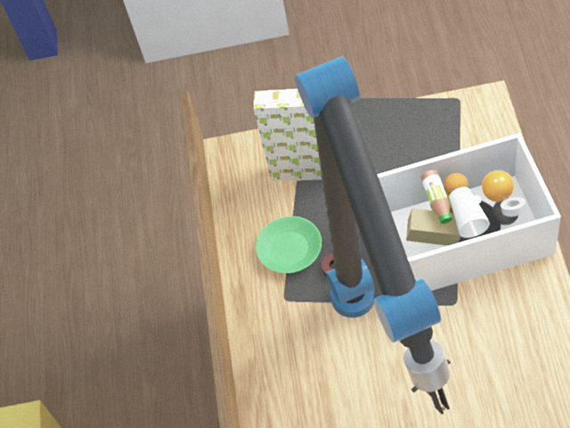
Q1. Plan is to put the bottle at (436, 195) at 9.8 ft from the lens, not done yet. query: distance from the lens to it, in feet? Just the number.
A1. 8.8

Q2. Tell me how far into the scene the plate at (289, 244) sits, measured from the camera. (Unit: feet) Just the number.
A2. 9.3

